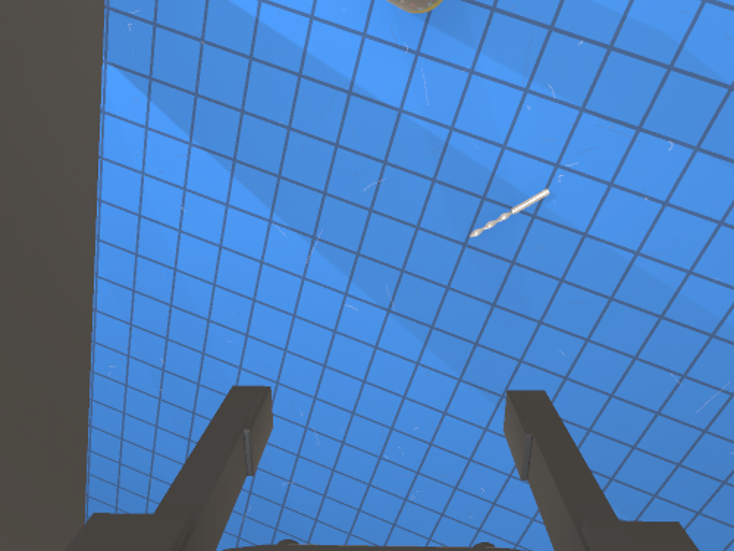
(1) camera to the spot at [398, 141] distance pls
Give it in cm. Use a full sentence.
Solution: The camera depth at the spot at [398, 141] is 36.2 centimeters.
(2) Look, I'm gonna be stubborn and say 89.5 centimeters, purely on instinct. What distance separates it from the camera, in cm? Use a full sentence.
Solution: The camera is separated from the spot at [398, 141] by 36.2 centimeters.
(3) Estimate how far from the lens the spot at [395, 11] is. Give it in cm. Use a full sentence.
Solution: The depth of the spot at [395, 11] is 33 centimeters.
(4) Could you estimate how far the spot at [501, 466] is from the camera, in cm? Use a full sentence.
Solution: Seen from the camera, the spot at [501, 466] lies at a depth of 44.9 centimeters.
